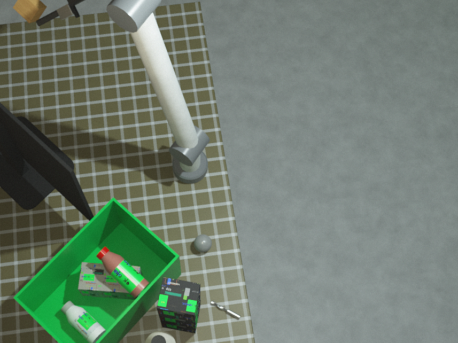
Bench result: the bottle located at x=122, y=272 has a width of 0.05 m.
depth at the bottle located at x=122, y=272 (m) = 1.75
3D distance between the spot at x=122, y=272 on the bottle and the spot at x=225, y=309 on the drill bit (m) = 0.29
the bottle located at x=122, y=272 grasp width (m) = 0.05
